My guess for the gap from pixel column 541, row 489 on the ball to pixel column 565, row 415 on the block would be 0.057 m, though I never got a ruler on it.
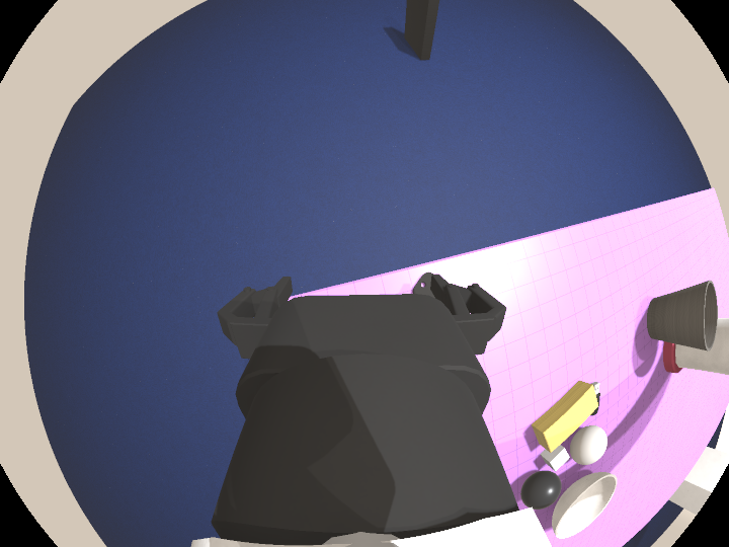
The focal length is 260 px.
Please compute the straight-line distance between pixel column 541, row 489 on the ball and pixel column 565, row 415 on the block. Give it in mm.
75 mm.

